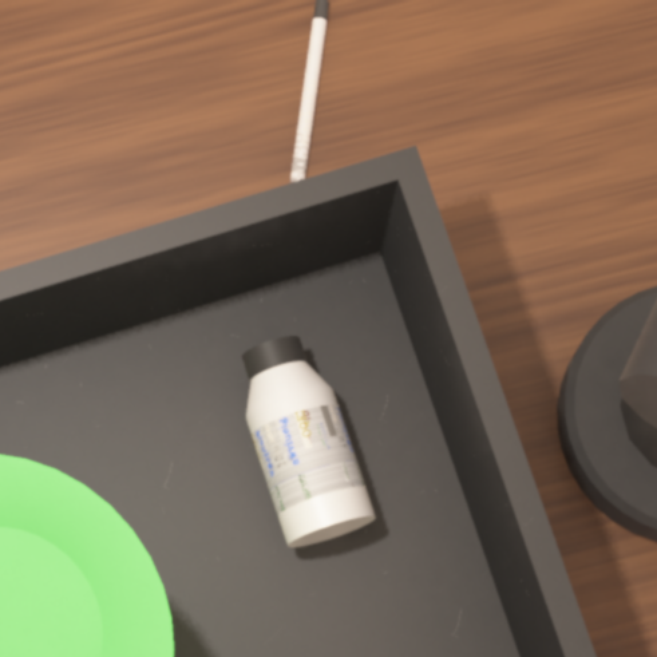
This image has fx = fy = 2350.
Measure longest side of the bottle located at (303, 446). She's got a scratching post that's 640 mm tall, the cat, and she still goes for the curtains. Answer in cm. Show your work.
Distance from the camera ≈ 113.2 cm
Edge pixels: (268, 341), (333, 536)
Span in the image = √((333 − 268)² + (536 − 341)²) = 206 px
True span = distance from the camera × span in the image / focal length = 113.2 × 206 / 2350 = 9.9 cm
